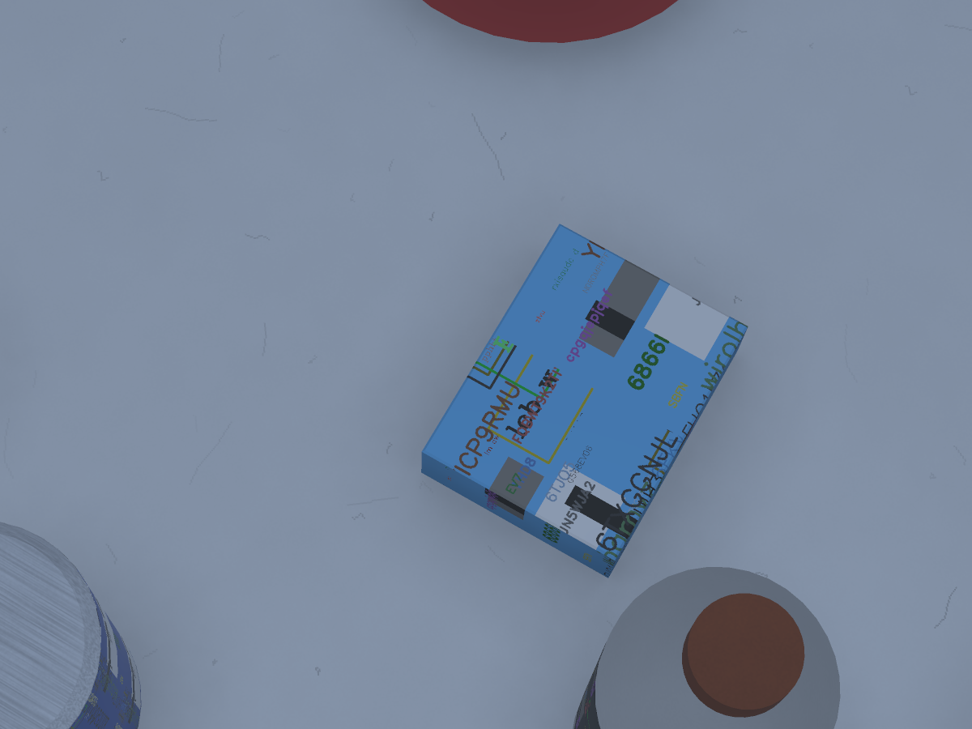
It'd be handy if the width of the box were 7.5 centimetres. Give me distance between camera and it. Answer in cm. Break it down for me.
Physical span ~ 7.3 cm
Edges: (487, 344), (679, 453)
Span in the image = sqrt((679 - 487)**2 + (453 - 344)**2) = 221 px
Focal length ~ 2320 px
Depth = focal length * physical span / span in the image = 2320 * 7.3 / 221 = 76.6 cm
